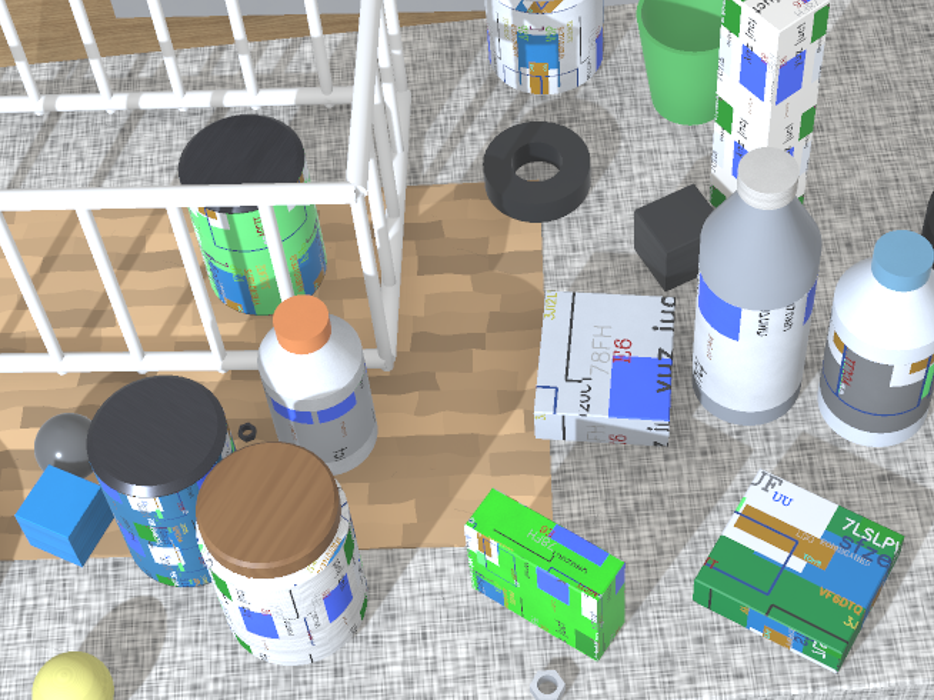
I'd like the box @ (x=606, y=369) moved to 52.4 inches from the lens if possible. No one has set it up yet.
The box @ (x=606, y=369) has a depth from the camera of 41 inches.
